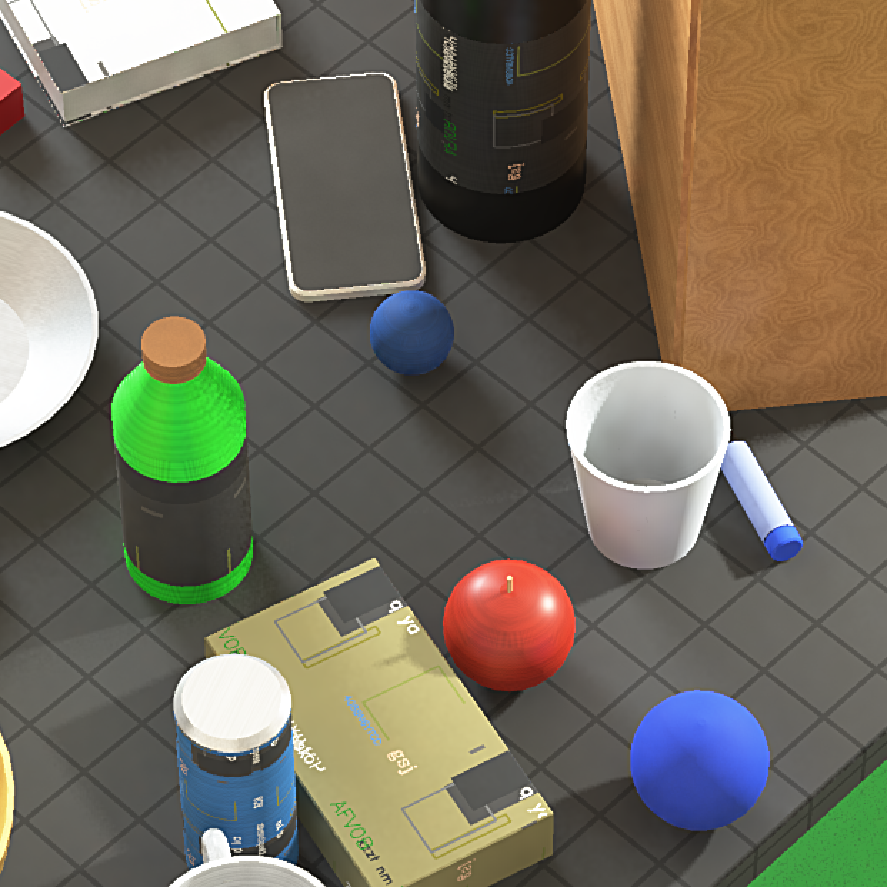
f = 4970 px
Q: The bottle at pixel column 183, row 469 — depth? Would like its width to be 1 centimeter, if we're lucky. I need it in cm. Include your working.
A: True span ≈ 6.2 cm
Opposite edges: (117, 465), (248, 455)
Span in pixels = √((248 − 117)² + (465 − 455)²) = 131 px
Depth = focal length × true span ÷ span in pixels = 4970 × 6.2 ÷ 131 = 235.2 cm
